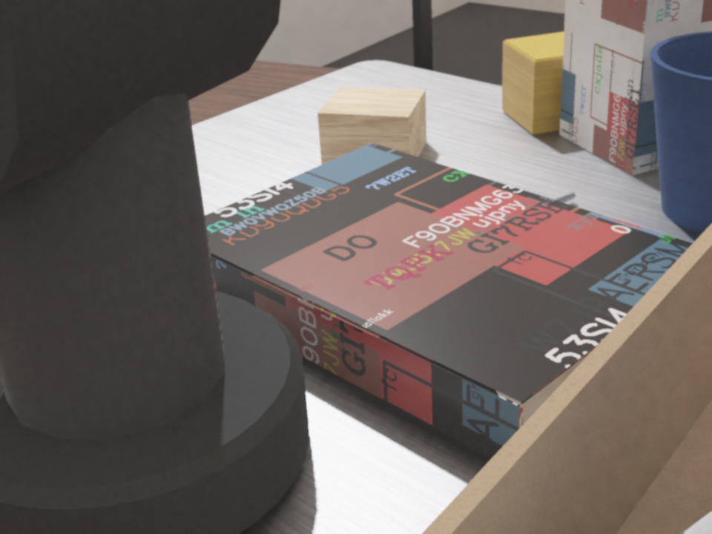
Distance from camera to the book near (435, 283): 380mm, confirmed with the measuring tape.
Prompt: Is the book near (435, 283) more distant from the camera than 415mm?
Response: No.

